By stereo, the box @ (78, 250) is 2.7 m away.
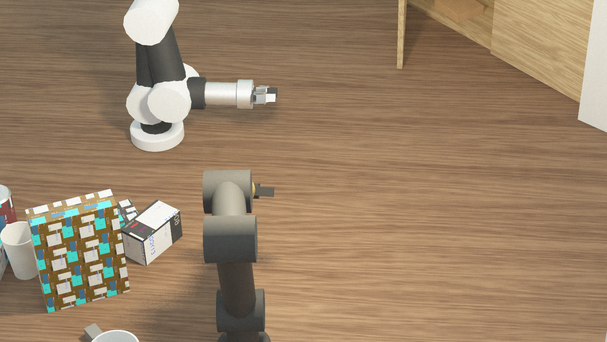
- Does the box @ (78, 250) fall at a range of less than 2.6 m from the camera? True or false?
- False.
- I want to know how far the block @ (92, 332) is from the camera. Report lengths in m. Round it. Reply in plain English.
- Depth: 2.7 m.
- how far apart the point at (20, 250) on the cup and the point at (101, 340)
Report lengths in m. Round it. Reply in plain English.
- It comes to 0.6 m.
